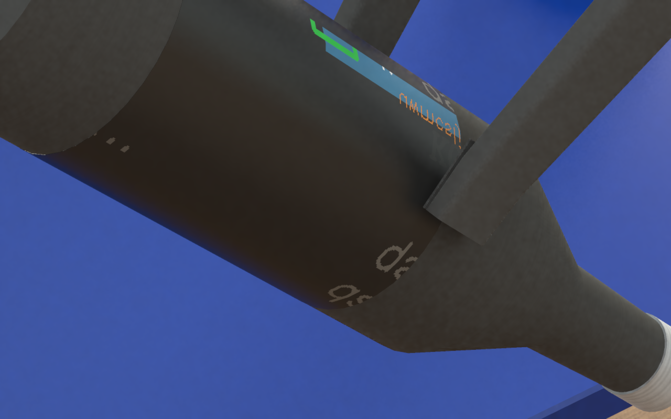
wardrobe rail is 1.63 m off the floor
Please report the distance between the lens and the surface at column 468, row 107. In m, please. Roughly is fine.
Approximately 1.1 m.

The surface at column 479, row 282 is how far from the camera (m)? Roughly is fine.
Approximately 0.64 m.

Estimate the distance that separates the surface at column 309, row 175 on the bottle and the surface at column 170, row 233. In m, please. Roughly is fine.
Approximately 0.44 m.

